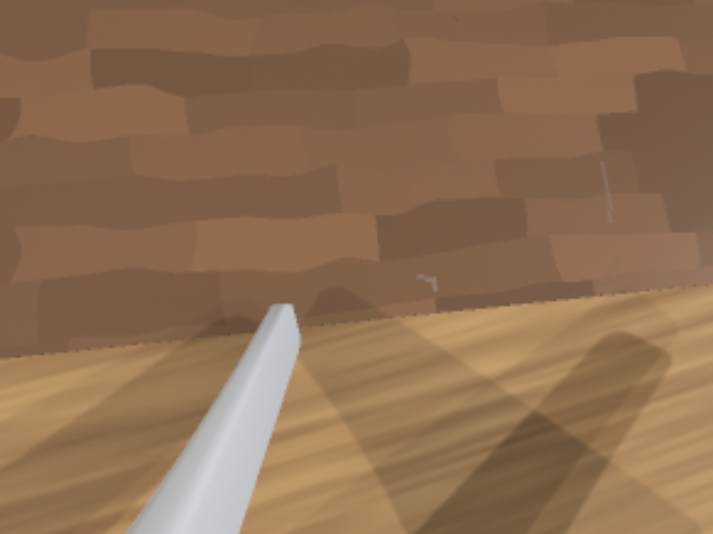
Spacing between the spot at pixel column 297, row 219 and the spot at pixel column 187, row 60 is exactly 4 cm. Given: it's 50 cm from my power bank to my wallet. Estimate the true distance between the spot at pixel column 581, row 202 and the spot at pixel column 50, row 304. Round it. 10 cm.
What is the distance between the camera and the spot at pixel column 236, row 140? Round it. 12 cm.
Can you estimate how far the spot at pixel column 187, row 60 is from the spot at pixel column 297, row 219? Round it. 4 cm.
